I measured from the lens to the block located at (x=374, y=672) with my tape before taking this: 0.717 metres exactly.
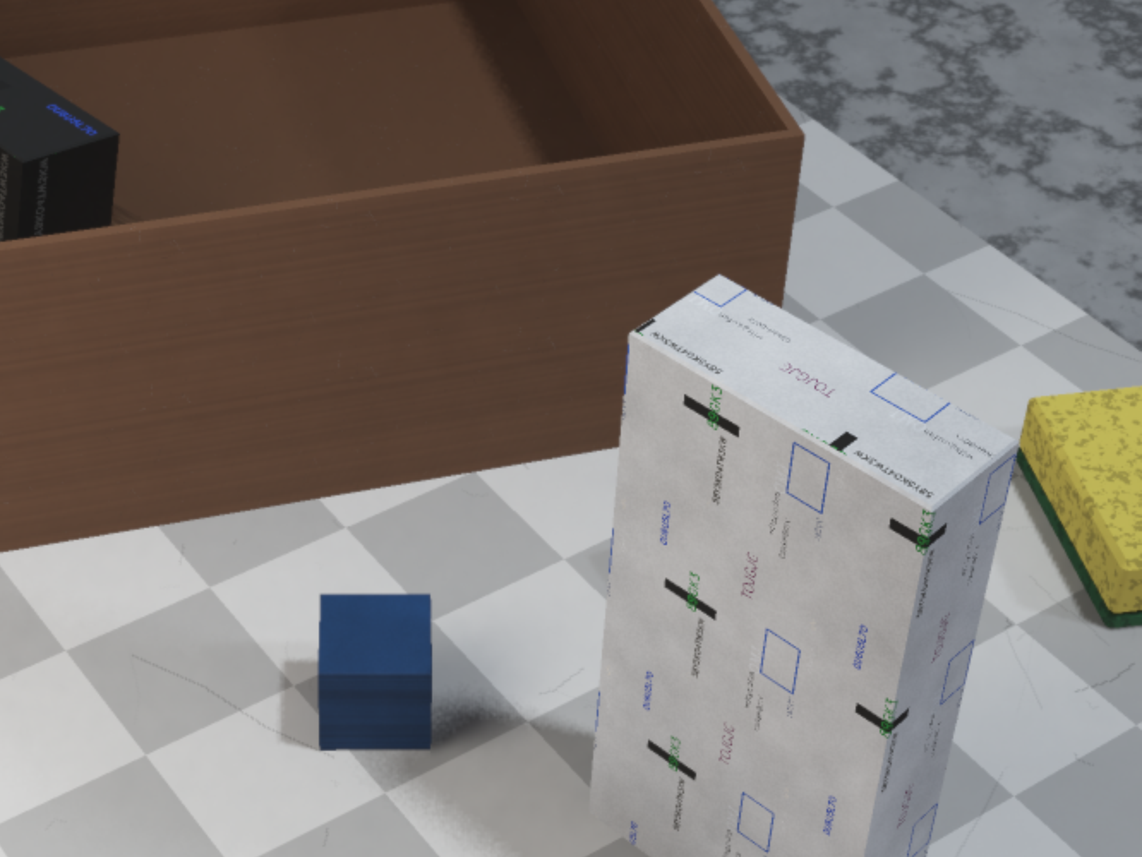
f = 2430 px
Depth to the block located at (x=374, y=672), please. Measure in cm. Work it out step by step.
Depth ~ 71.7 cm, as given
No estimate is needed, so the answer is 71.7 cm.
